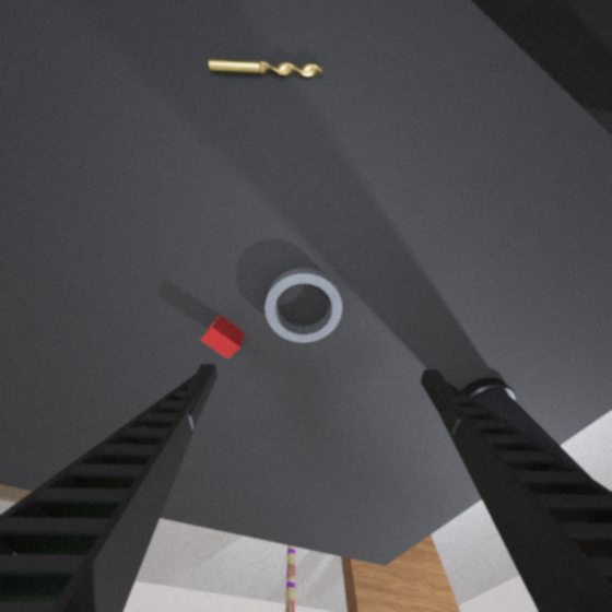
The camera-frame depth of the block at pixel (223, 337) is 32.6 centimeters.
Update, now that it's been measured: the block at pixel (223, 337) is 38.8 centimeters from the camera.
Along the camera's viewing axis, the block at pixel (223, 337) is 38.8 centimeters out.
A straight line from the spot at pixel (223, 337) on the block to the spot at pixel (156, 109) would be 30.3 centimeters long.
